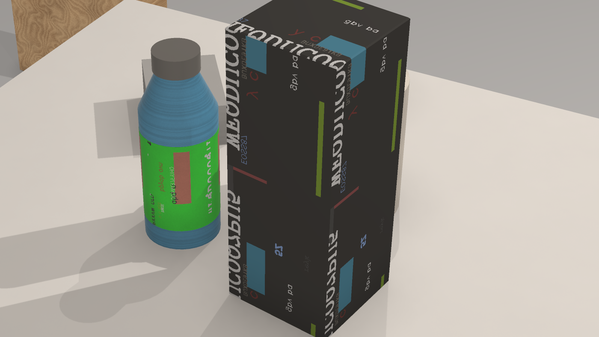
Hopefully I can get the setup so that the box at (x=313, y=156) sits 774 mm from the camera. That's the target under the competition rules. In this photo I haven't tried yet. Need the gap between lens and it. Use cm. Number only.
63.7
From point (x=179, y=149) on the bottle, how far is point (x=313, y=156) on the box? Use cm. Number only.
12.3
